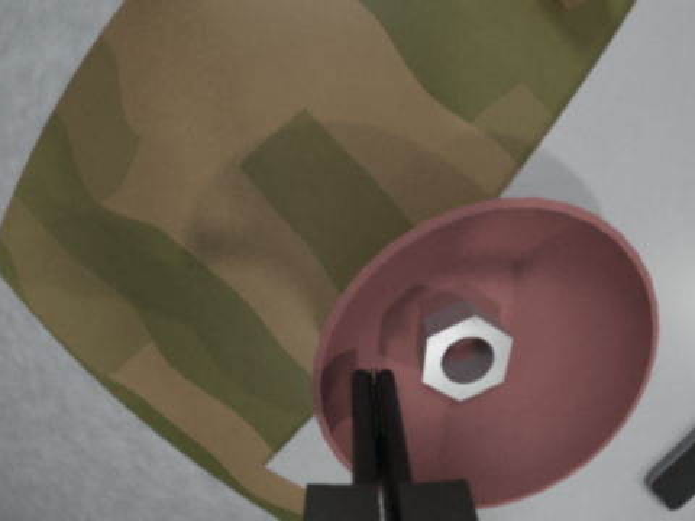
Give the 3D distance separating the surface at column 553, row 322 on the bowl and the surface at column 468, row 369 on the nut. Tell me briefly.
I get 1.7 inches.
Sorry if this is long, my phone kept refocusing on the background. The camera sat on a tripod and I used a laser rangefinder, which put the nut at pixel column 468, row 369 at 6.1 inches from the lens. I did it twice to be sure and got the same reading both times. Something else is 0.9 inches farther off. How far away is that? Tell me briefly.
That comes to 7 inches.
